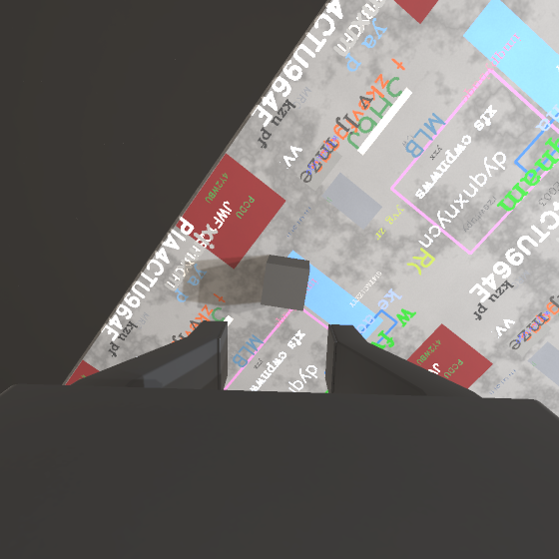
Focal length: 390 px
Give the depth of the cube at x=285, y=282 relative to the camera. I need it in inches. 8.2
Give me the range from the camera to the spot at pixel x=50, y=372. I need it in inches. 45.3
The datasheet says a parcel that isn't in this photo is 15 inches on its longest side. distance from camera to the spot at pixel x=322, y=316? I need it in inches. 9.4
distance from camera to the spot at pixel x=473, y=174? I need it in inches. 8.4
